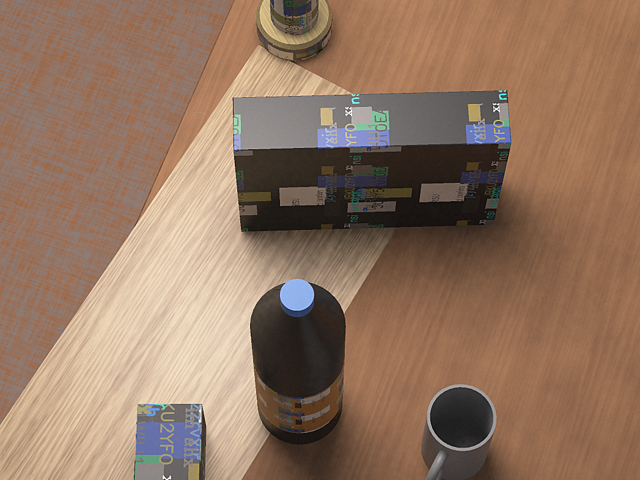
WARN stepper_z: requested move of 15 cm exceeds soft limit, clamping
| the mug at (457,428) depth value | 187 cm |
